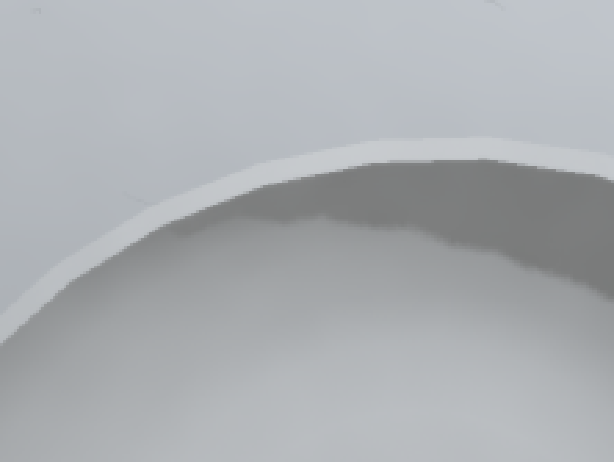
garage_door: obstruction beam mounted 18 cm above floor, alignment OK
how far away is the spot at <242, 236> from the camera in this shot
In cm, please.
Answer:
17.2 centimeters.
